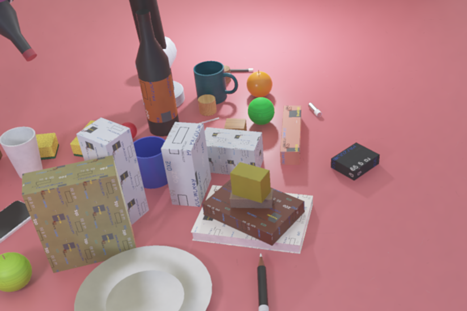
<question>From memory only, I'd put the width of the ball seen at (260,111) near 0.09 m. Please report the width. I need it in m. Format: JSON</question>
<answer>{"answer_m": 0.06}</answer>
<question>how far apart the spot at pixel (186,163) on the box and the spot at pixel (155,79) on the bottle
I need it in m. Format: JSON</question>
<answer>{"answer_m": 0.29}</answer>
